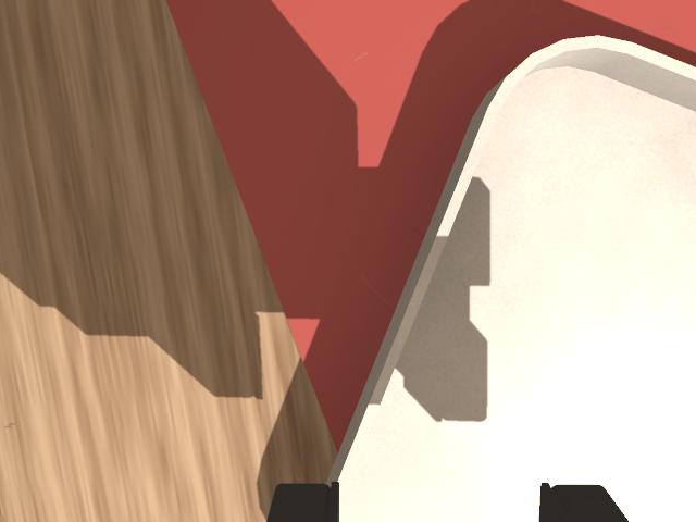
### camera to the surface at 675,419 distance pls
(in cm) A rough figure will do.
15 cm

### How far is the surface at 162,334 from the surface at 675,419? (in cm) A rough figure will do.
13 cm

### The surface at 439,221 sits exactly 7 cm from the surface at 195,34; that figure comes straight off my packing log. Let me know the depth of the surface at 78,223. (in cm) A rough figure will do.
15 cm

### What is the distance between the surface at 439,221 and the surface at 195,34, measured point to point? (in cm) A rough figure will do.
7 cm

